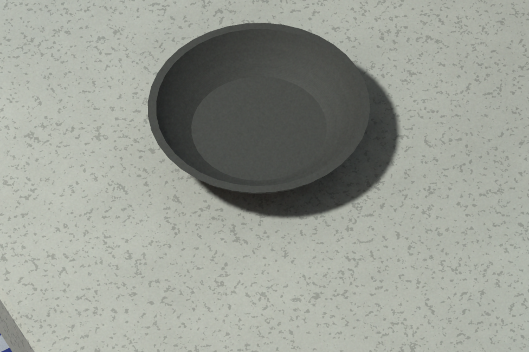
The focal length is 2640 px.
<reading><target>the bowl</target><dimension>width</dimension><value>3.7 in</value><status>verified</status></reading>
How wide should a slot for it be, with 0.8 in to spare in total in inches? 4.5
